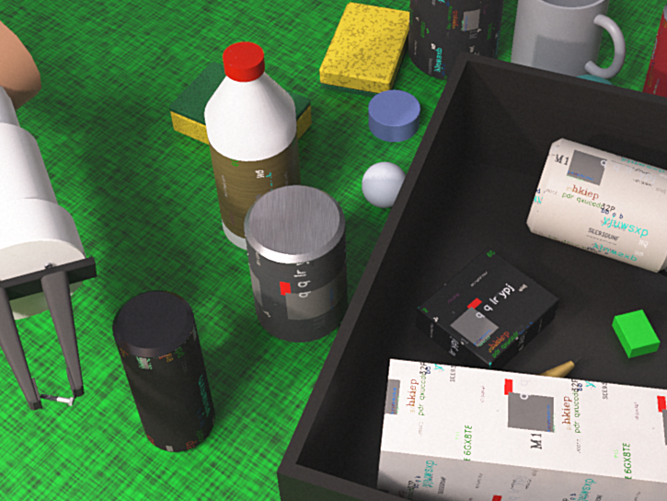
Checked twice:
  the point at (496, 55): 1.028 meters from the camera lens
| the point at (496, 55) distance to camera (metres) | 1.028 |
